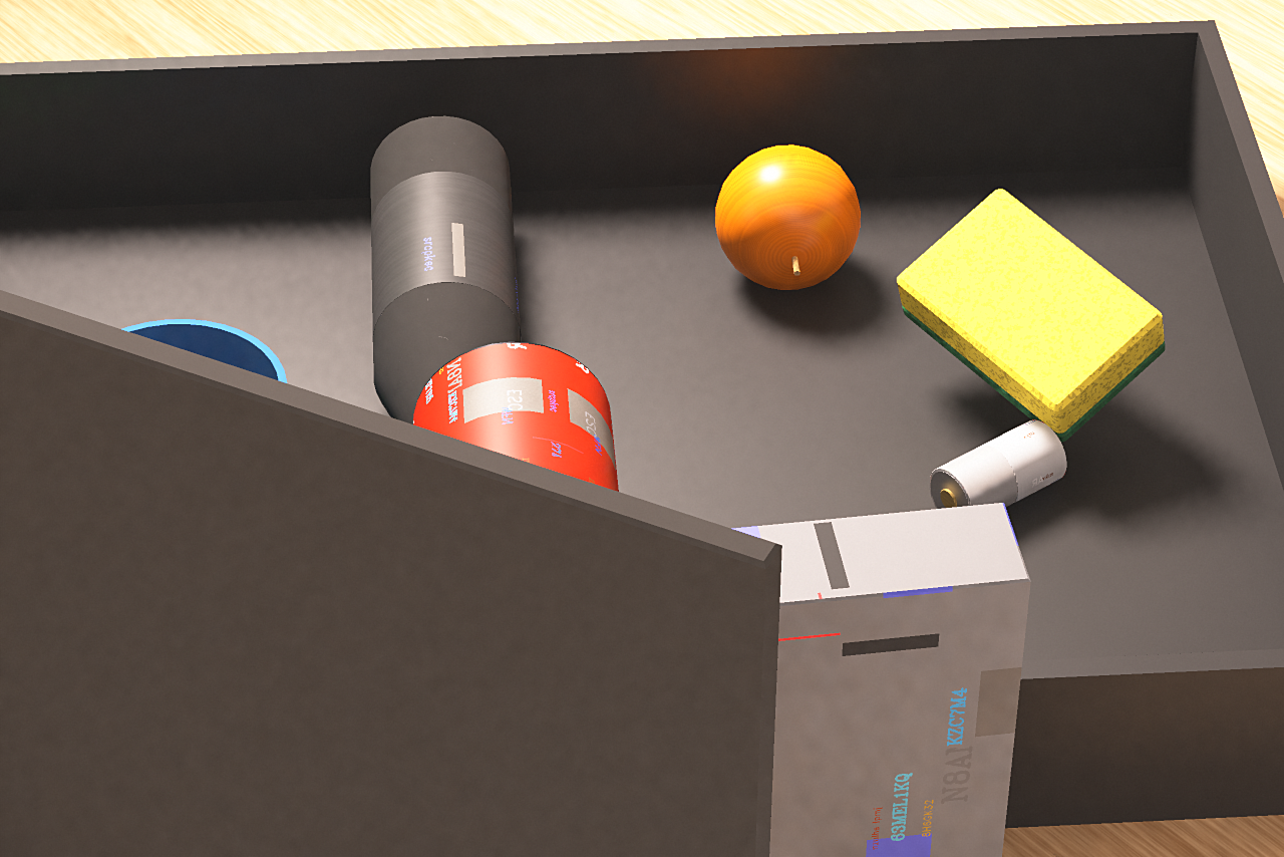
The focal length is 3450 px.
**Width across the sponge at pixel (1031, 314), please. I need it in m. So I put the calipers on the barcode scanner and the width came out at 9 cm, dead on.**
0.06m.

